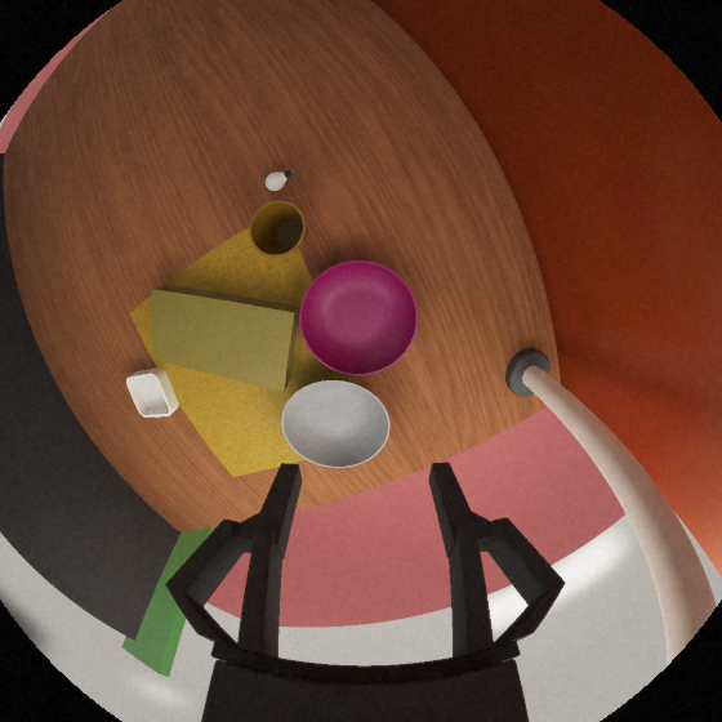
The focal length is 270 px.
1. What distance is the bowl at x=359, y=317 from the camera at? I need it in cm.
Approx. 38.2 centimeters.
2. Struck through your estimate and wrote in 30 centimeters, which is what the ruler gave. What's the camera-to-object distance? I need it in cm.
30 centimeters.
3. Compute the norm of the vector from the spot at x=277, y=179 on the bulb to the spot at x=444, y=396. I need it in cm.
Approx. 32.8 centimeters.
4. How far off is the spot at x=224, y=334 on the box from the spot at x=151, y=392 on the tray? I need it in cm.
Approx. 20.7 centimeters.
